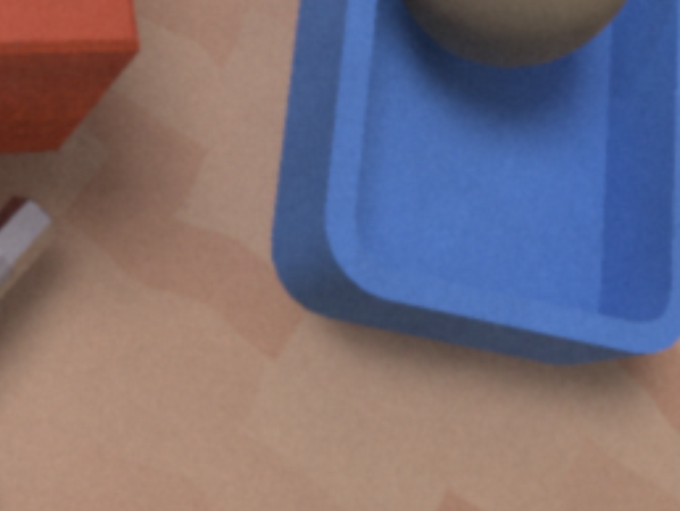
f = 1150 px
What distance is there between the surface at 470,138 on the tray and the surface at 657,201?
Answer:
0.036 metres
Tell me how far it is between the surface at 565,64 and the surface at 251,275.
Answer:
0.081 metres
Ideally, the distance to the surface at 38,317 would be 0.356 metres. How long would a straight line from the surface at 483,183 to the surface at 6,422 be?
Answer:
0.1 metres
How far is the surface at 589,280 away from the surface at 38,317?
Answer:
0.107 metres
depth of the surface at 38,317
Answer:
0.183 metres
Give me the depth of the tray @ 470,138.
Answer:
0.224 metres
